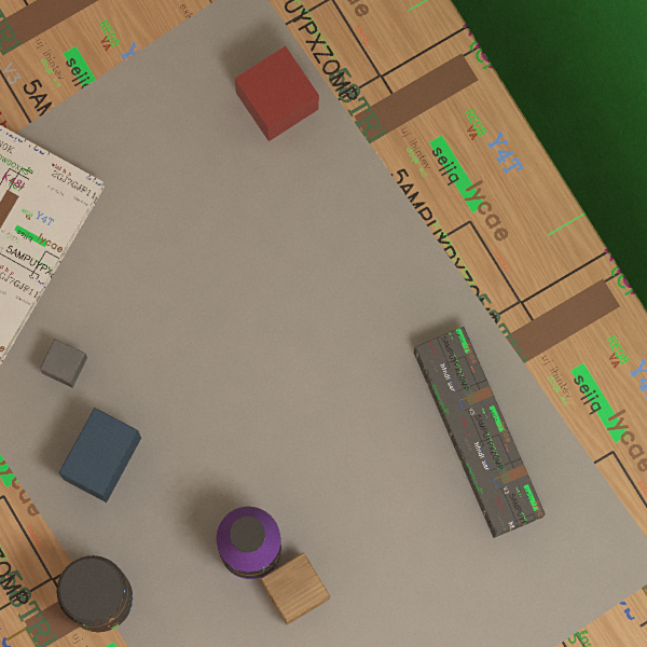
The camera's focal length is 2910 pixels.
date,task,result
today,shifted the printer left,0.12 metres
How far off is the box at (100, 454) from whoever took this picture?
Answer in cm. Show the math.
True size: about 5.0 cm
Edges: (75, 441), (125, 468)
Size in the image = sqrt((125 - 75)^2 + (468 - 441)^2) = 57 px
Distance = focal length * true size / size in the image = 2910 * 5.0 / 57 = 255.3 cm
